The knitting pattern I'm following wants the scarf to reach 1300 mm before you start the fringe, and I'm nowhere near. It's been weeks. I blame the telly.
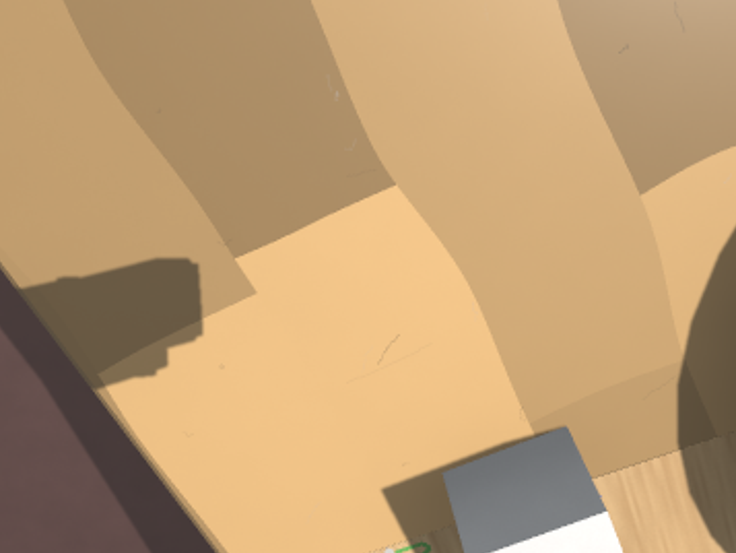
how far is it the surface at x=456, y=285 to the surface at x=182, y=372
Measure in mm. The distance is about 73 mm.
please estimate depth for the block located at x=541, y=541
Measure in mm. About 258 mm.
